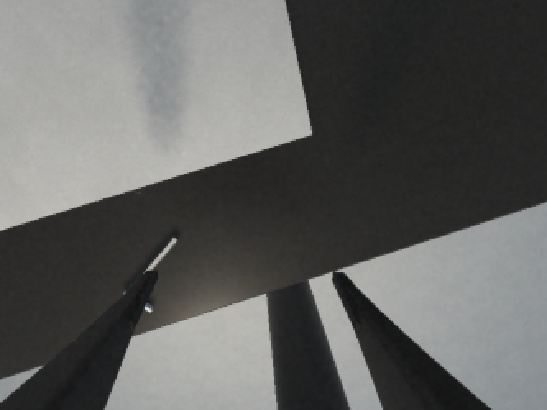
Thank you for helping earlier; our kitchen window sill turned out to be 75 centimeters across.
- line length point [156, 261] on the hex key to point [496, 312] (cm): 133.5
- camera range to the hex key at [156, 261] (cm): 16.4
